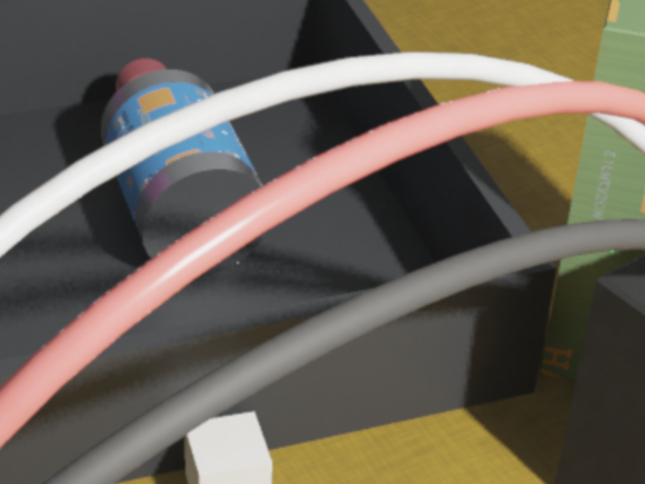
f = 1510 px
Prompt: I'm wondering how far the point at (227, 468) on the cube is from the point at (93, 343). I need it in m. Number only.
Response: 0.316

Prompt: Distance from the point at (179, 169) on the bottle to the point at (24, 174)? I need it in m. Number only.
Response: 0.134

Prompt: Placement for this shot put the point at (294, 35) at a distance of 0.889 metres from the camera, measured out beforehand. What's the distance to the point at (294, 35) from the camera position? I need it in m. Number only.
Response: 0.889

